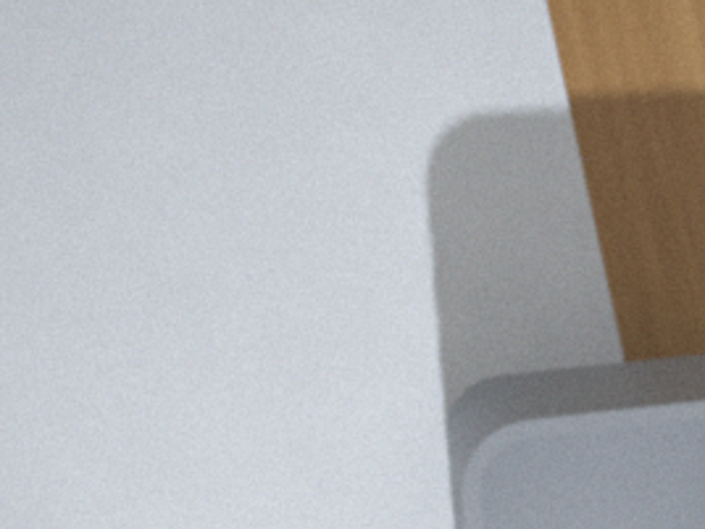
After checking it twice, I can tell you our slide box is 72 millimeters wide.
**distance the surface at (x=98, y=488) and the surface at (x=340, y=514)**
50 millimeters

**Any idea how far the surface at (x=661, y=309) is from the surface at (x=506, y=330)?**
36 millimeters

